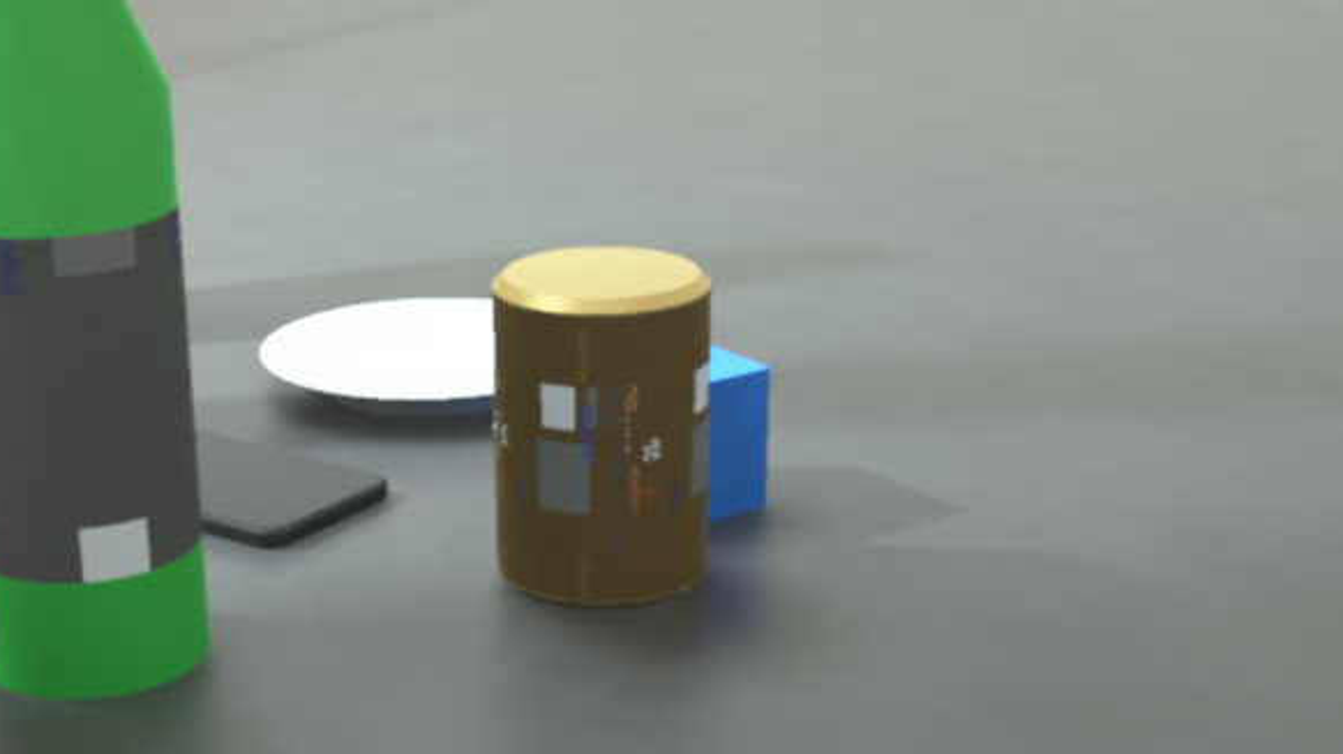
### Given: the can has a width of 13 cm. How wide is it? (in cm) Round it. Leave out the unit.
13

